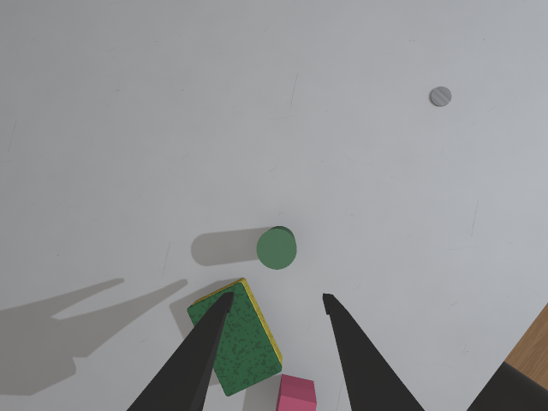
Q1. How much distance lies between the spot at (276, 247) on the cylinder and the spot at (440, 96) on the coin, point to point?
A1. roughly 249 mm

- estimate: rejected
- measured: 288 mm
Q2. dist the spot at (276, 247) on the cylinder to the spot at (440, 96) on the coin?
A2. 288 mm

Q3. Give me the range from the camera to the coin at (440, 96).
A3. roughly 340 mm

